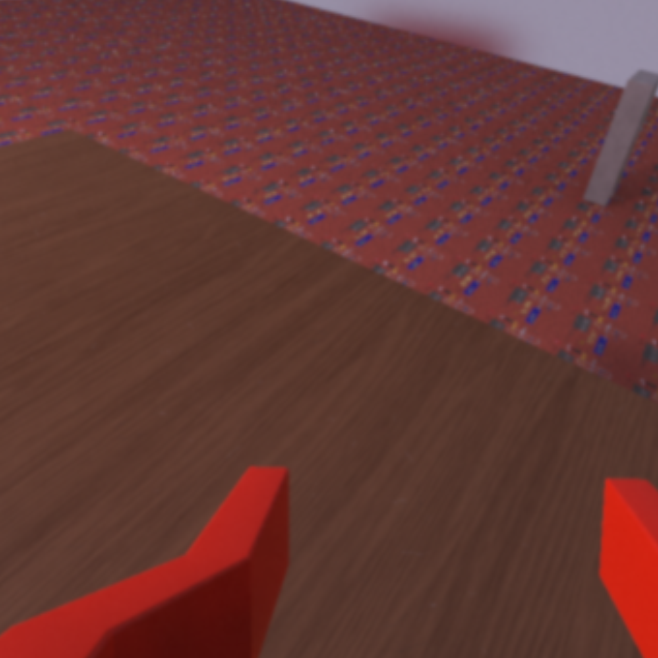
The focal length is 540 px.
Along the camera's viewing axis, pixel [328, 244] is 1726 mm out.
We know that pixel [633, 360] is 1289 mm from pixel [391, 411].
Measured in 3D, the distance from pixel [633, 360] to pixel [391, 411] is 1289 mm.
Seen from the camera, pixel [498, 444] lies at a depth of 359 mm.
